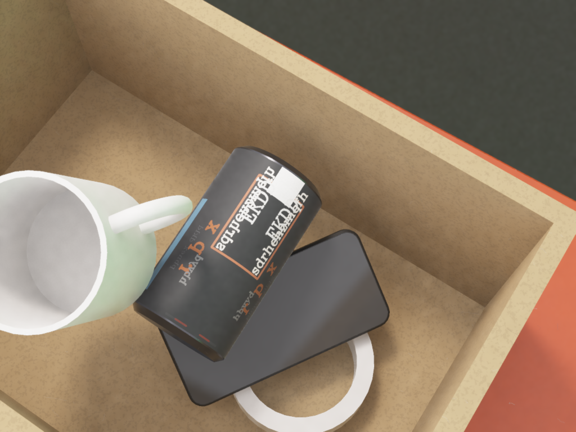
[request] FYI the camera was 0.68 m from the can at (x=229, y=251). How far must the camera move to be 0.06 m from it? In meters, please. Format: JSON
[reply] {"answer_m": 0.62}
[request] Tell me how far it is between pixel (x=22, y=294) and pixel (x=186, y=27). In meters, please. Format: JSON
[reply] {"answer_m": 0.251}
